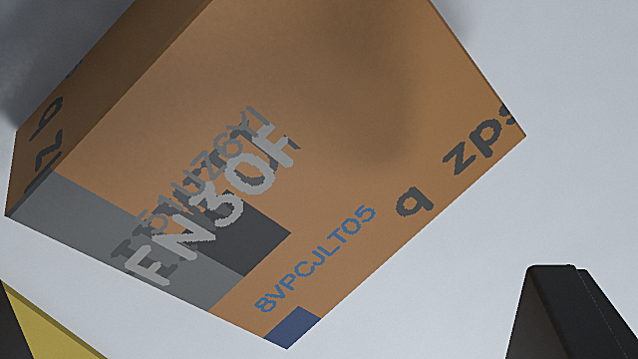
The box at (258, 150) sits 135 millimeters from the camera.
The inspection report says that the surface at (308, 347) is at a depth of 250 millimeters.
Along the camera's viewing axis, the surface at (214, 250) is 149 millimeters out.
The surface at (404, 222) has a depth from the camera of 168 millimeters.
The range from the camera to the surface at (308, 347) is 250 millimeters.
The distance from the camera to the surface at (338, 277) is 171 millimeters.
